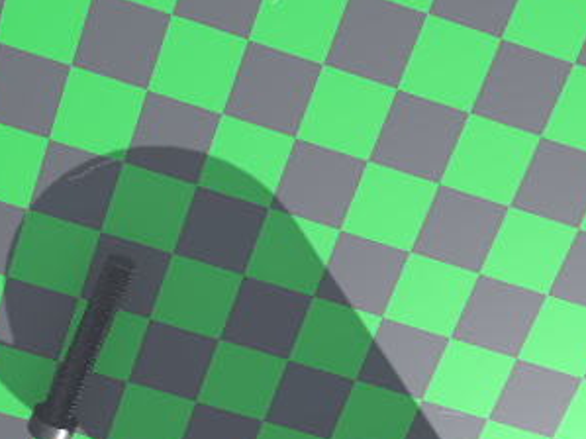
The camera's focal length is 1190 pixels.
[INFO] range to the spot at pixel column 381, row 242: 0.231 m.
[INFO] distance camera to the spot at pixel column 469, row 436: 0.247 m.
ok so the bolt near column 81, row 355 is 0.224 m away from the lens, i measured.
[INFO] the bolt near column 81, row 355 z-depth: 0.224 m.
